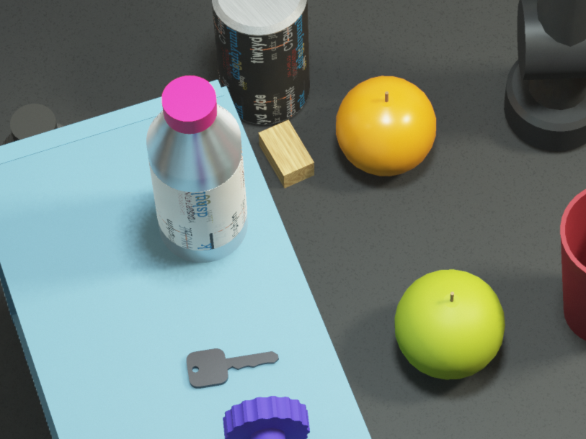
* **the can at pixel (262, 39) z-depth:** 4.9 feet
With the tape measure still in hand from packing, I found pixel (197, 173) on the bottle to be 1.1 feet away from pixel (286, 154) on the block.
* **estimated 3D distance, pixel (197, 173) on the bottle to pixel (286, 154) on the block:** 1.1 feet
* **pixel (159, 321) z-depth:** 4.1 feet
